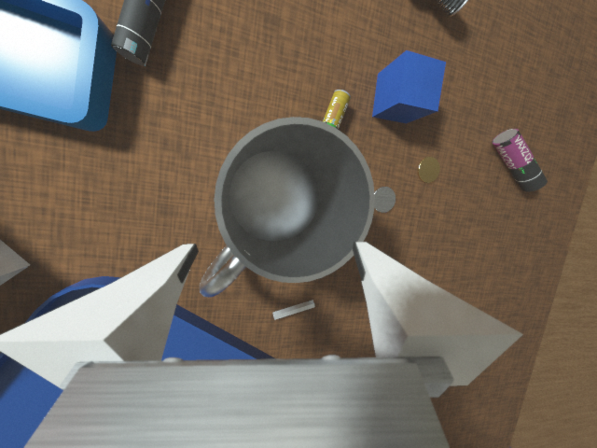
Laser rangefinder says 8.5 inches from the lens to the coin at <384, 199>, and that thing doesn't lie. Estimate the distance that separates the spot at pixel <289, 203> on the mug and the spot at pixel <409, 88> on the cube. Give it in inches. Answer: The Euclidean distance from the spot at pixel <289, 203> on the mug to the spot at pixel <409, 88> on the cube measures 4.9 inches.
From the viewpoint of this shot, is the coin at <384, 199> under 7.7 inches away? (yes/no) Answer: no
